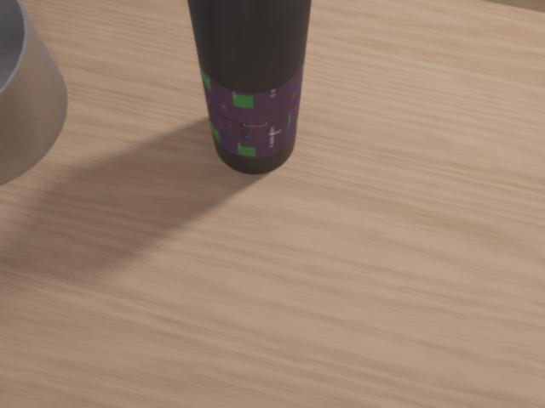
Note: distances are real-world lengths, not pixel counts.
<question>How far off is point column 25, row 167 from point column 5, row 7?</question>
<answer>16.6 cm</answer>
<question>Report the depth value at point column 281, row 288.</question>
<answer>52.2 cm</answer>
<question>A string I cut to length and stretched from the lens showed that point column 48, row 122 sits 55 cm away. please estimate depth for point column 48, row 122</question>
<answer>55 cm</answer>
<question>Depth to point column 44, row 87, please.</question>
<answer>52.6 cm</answer>
